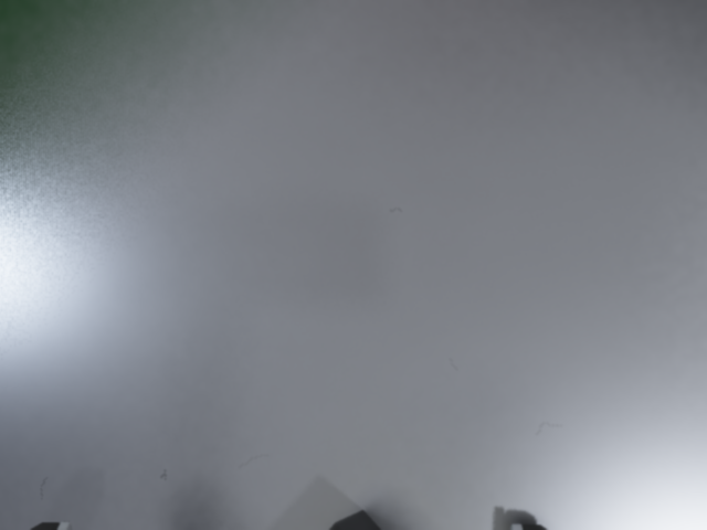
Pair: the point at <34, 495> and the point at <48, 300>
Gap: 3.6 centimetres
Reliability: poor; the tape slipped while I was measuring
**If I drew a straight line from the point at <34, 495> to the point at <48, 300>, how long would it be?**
About 5.5 centimetres

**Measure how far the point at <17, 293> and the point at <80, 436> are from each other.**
About 5.1 centimetres

